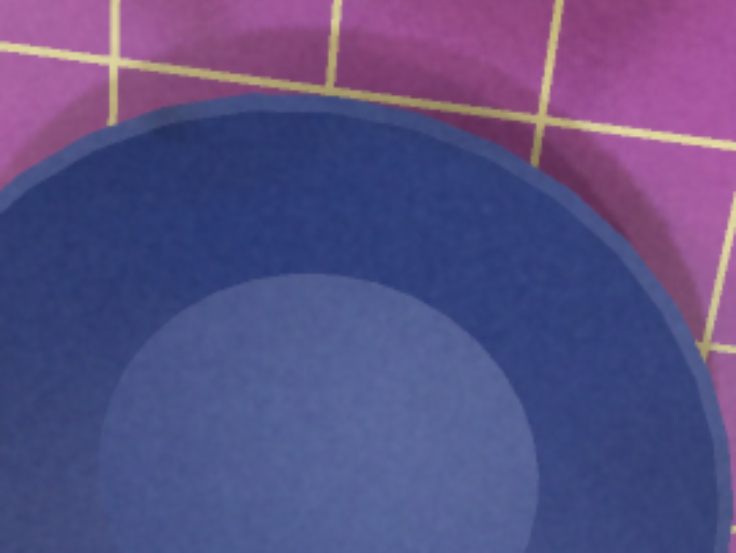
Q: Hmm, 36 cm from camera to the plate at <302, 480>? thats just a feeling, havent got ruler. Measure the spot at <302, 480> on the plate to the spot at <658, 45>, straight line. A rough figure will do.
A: around 12 cm
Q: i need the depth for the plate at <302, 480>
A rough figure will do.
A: around 21 cm
